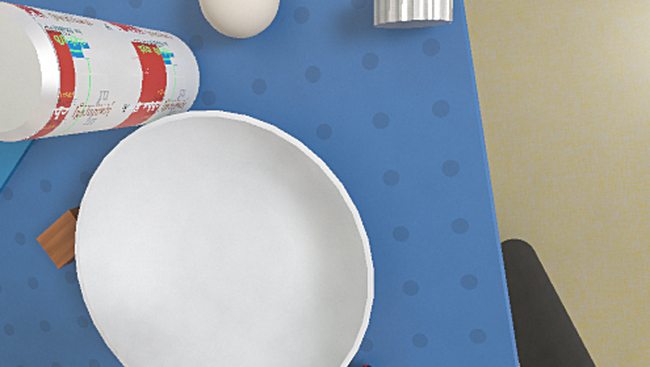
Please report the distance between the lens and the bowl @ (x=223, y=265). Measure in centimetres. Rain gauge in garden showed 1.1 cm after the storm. 34.3
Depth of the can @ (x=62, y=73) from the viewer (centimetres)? 20.6
